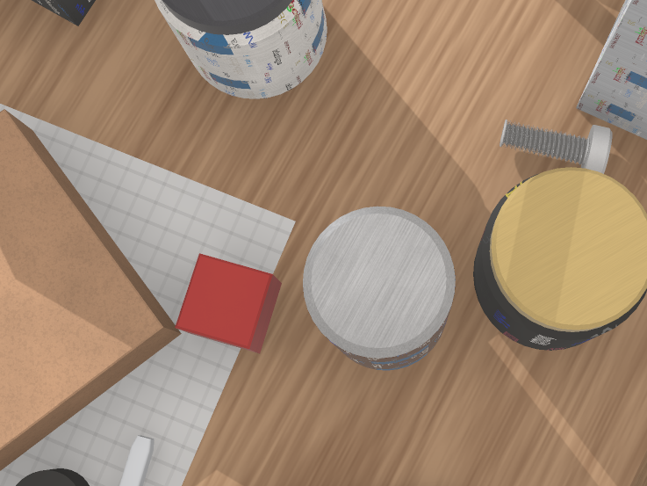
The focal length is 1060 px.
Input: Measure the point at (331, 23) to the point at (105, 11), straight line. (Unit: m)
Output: about 0.13 m
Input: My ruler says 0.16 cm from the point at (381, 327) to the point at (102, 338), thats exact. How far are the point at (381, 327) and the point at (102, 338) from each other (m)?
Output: About 0.16 m, going by the photo. Is 0.16 cm a typo?
